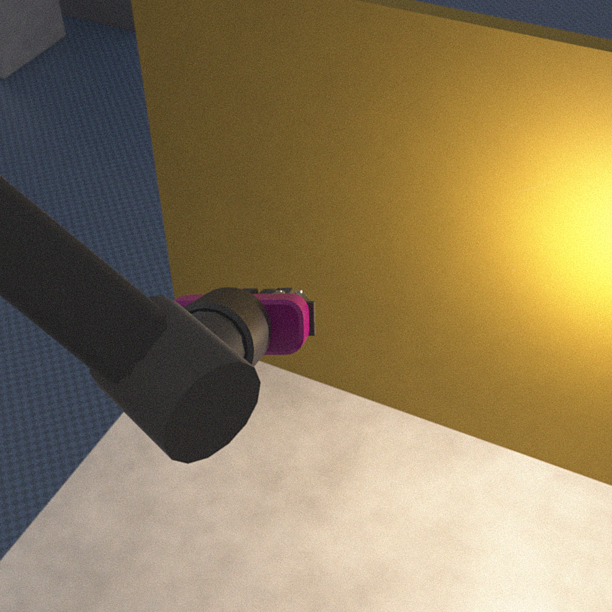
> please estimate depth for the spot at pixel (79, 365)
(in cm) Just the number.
222.8
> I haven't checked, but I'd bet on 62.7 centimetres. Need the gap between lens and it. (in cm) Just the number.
222.8
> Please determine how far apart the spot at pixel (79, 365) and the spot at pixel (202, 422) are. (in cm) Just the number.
183.8
